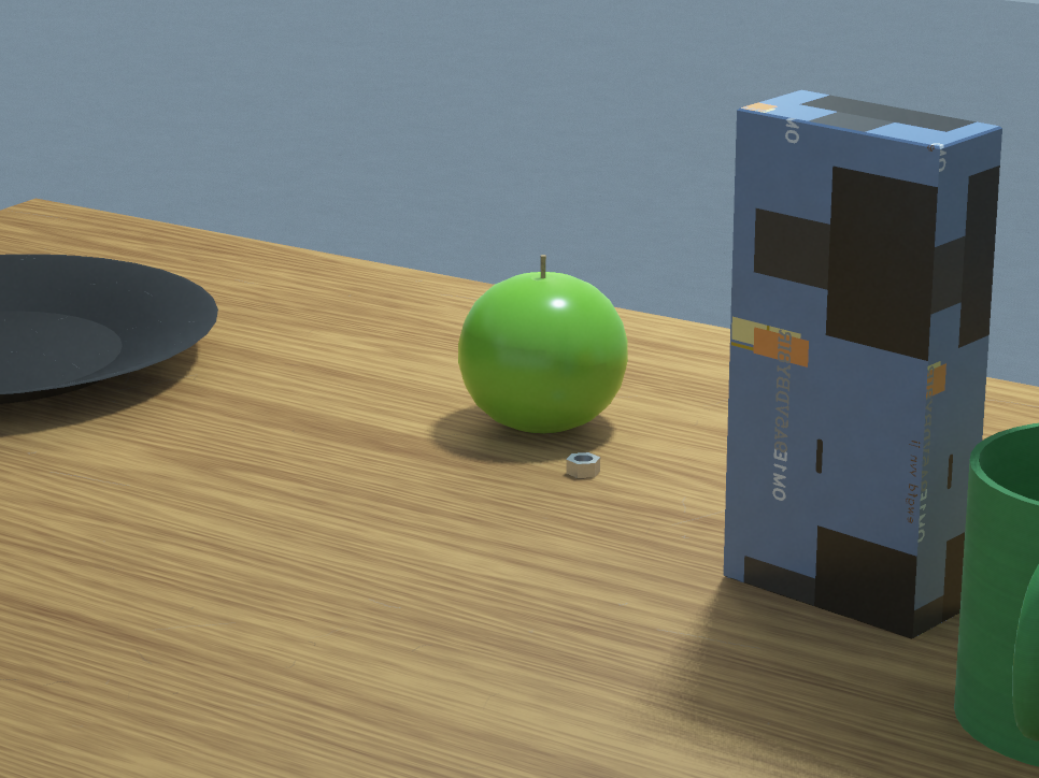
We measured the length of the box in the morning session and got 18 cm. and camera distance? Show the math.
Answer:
True size = 18.0 cm (as stated)
Opposite edges: (838, 613), (871, 102)
Size in the image = sqrt((871 - 838)**2 + (613 - 102)**2) = 512 px
Focal length ~ 2720 px
Depth = focal length * true size / size in the image = 2720 * 18.0 / 512 = 95.6 cm
